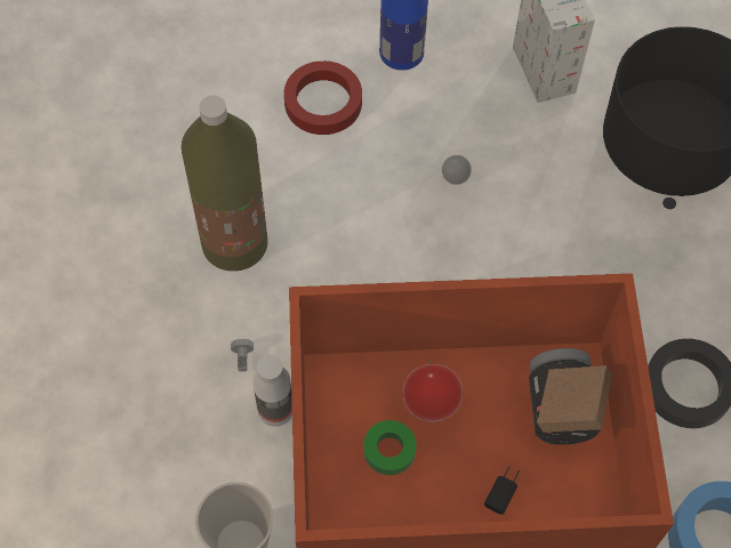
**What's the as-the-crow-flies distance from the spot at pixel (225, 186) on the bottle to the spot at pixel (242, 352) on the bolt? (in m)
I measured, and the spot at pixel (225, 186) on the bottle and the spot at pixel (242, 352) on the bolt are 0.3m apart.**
0.3m

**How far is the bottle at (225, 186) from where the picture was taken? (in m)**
1.99m

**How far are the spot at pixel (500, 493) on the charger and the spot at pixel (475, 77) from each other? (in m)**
0.81m

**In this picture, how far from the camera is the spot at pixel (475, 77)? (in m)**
2.43m

